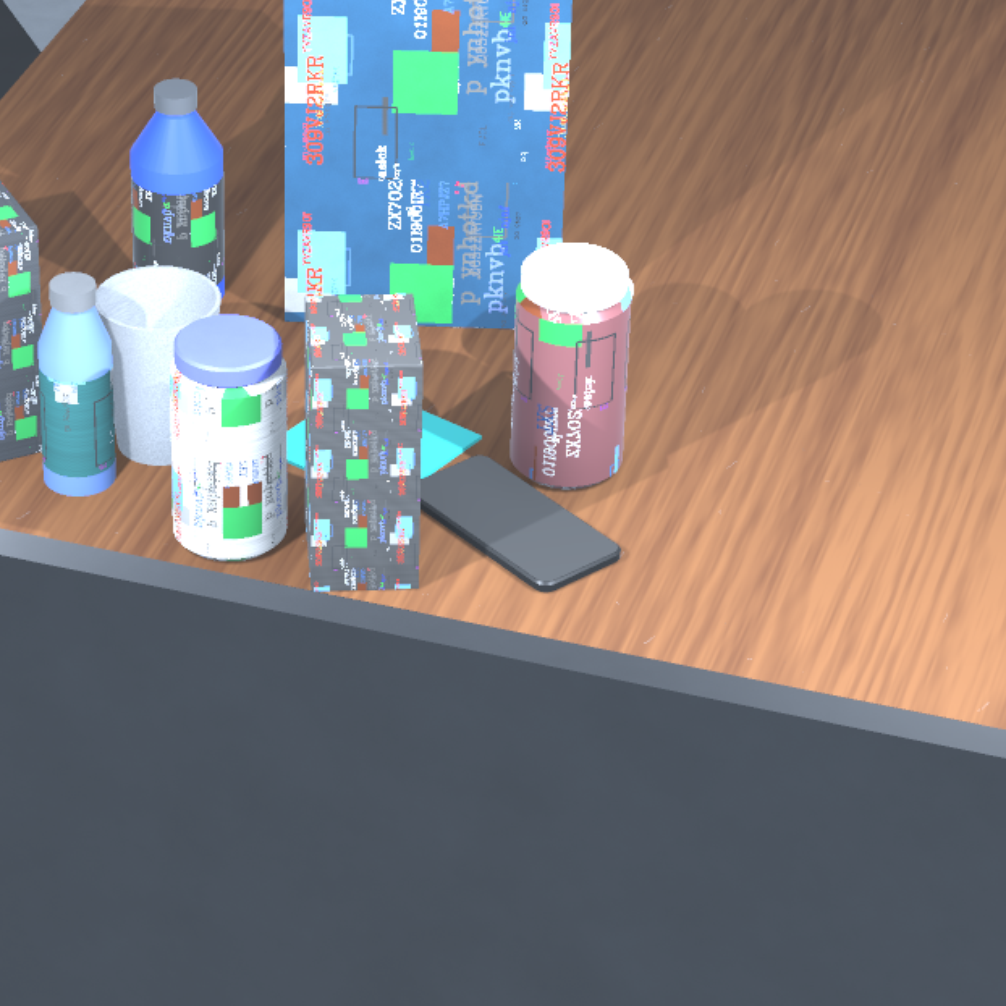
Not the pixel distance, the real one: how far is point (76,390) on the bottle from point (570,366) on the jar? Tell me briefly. 0.32 meters
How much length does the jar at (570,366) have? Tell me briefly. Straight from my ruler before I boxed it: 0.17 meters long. You said it's 0.17 meters.
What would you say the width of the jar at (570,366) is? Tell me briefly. 0.08 meters wide.
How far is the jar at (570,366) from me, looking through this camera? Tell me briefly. The depth is 2.72 meters.
